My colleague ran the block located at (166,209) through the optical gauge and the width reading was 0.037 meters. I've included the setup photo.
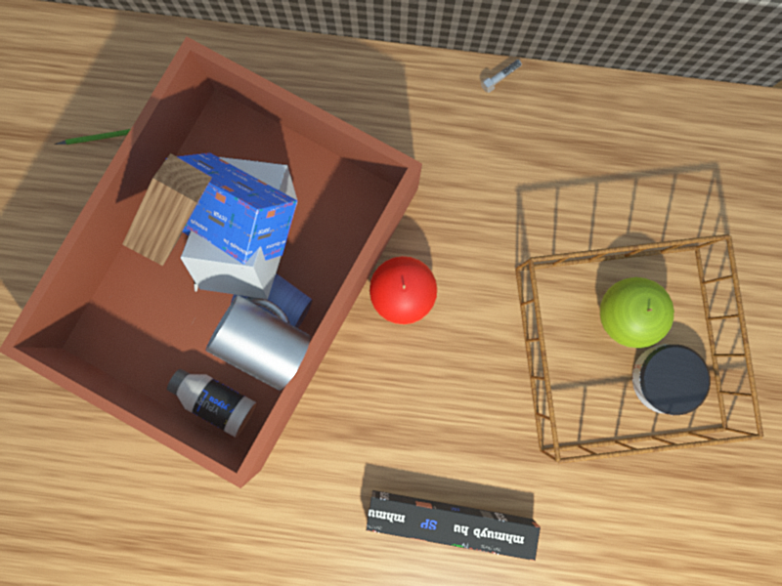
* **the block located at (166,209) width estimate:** 0.037 meters.
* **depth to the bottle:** 0.651 meters.
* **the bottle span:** 0.082 meters.
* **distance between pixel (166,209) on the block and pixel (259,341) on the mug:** 0.128 meters.
